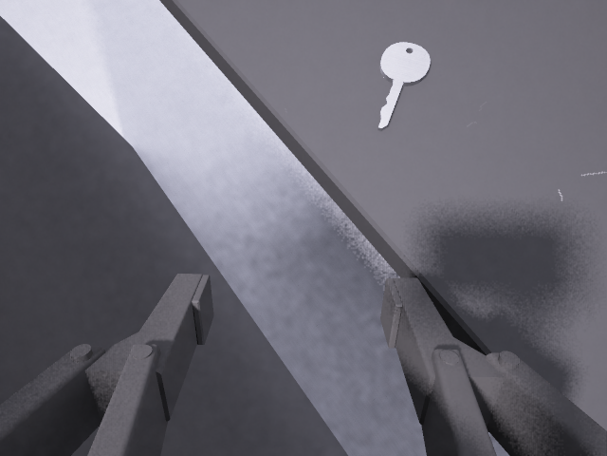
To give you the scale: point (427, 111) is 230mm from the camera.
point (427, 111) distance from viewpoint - 230mm
